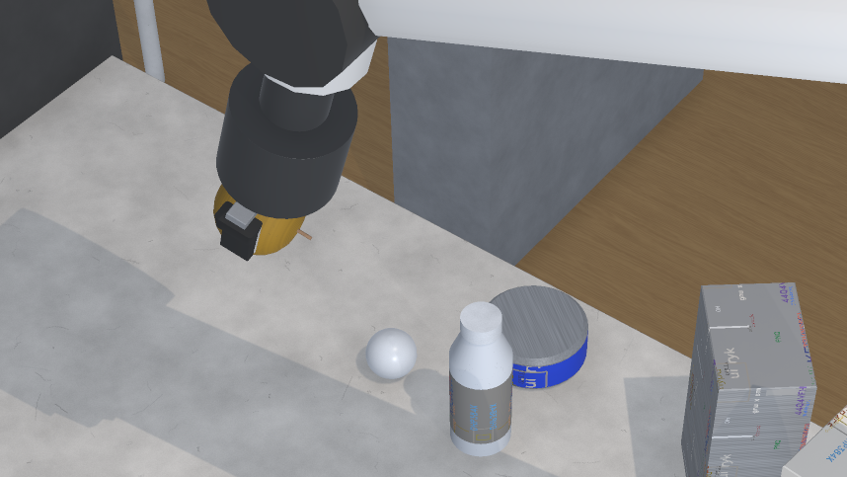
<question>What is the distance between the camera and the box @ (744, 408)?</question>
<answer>1.3 metres.</answer>
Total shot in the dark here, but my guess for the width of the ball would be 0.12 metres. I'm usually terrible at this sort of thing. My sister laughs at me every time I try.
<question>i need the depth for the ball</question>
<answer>1.49 metres.</answer>
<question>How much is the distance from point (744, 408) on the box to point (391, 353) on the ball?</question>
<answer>0.31 metres.</answer>
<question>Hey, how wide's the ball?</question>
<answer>0.04 metres.</answer>
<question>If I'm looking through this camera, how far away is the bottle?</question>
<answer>1.4 metres.</answer>
